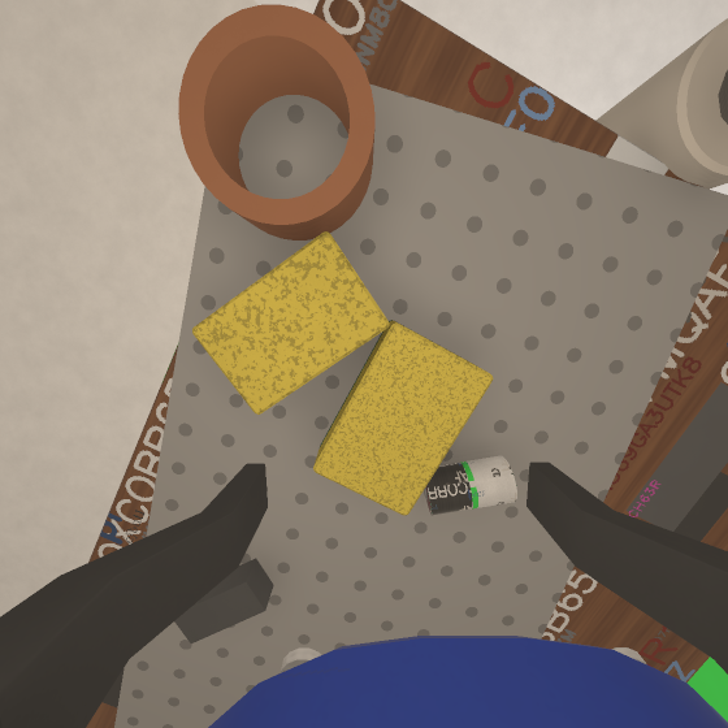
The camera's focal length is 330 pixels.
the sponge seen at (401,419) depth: 21 cm
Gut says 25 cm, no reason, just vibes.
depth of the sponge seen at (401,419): 21 cm
